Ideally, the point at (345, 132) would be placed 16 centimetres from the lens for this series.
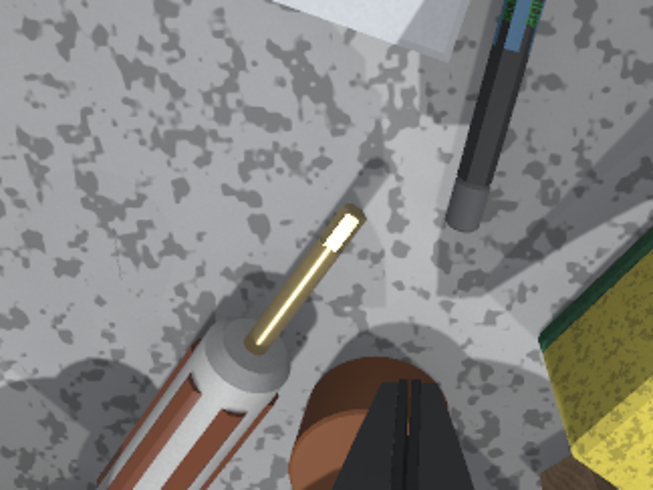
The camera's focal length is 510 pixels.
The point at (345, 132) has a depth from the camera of 12.2 centimetres.
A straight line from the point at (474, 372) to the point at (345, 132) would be 7.7 centimetres long.
